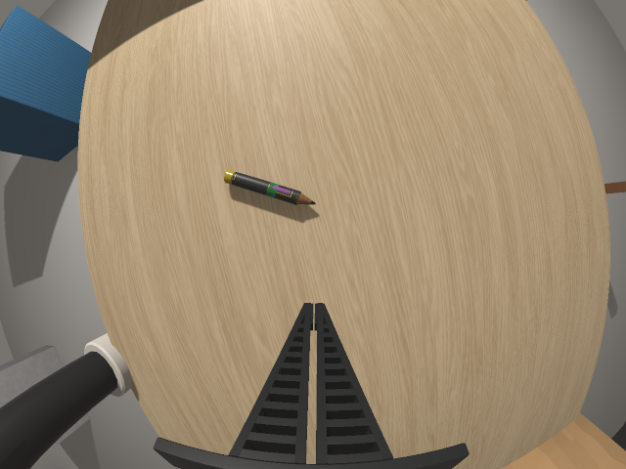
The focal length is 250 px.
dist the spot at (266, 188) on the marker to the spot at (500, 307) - 10.8 inches.
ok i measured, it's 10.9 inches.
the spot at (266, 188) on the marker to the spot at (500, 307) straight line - 10.9 inches.
